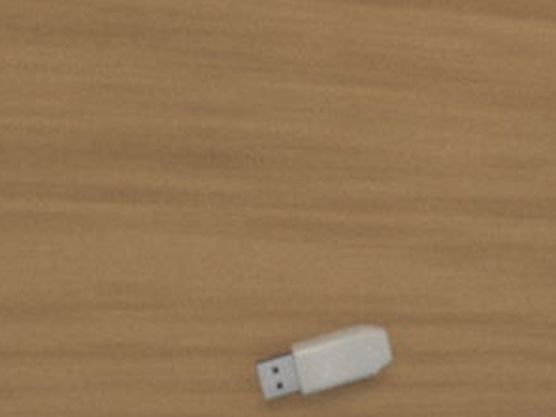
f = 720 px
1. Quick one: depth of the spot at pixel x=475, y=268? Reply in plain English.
Approximately 9.4in.
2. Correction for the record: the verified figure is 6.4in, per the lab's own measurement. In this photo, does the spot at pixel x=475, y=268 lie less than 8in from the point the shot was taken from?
Yes.
